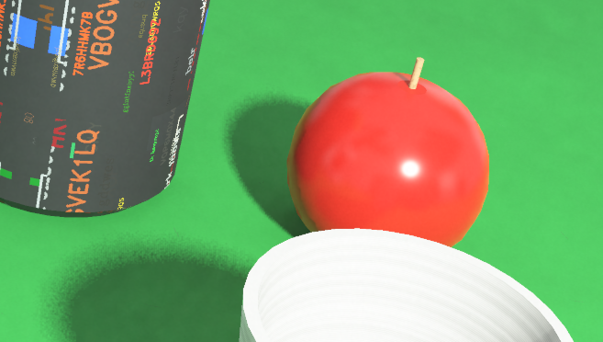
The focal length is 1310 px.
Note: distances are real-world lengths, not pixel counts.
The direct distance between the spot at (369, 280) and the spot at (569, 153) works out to 269mm.
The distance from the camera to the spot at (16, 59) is 392mm.
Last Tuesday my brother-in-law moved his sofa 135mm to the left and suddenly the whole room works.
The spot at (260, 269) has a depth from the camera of 276mm.
